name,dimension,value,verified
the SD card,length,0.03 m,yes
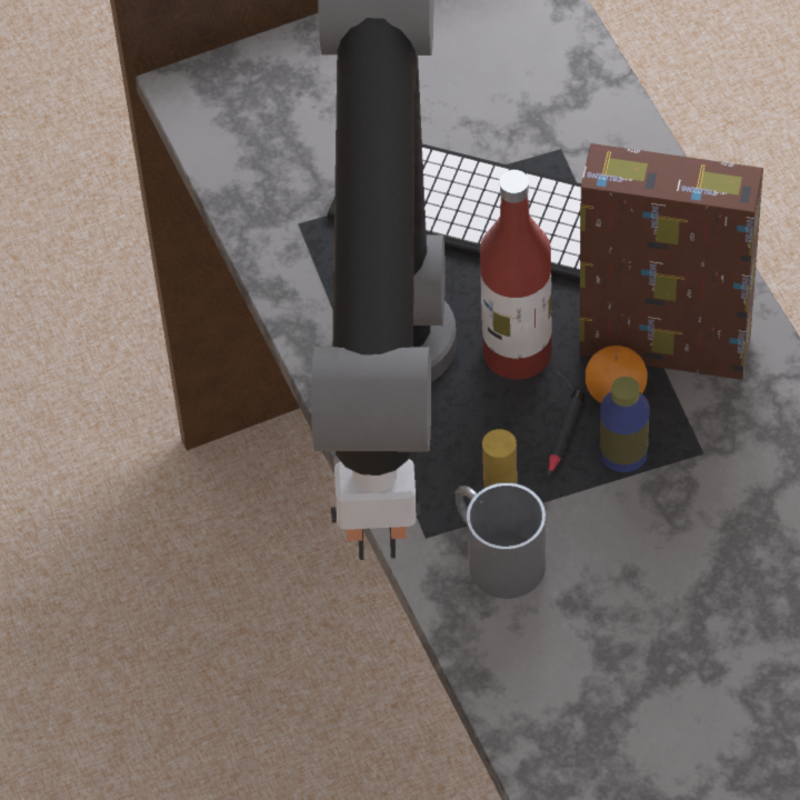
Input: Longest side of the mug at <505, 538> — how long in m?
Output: Around 0.12 m long.
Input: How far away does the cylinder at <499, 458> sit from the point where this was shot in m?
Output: It's 3.63 m away.
